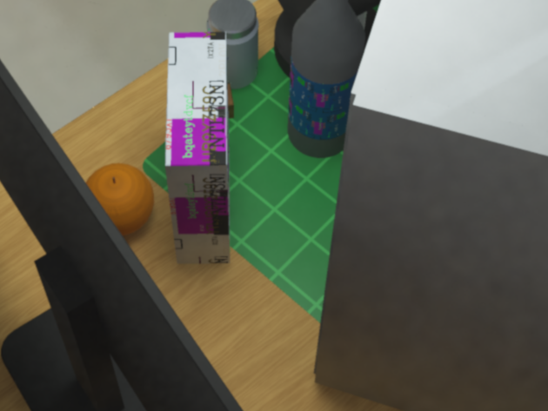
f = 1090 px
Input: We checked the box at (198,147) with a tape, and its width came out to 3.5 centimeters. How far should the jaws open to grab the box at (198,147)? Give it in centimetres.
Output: 3.5 cm
